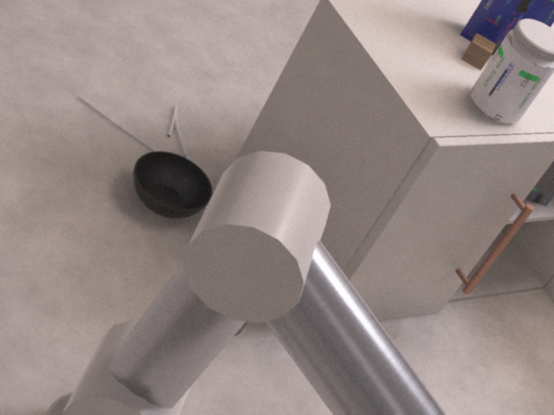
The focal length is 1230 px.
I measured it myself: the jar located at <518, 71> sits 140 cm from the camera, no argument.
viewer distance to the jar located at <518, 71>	140 cm.
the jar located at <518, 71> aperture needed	7 cm.
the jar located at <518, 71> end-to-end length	13 cm.
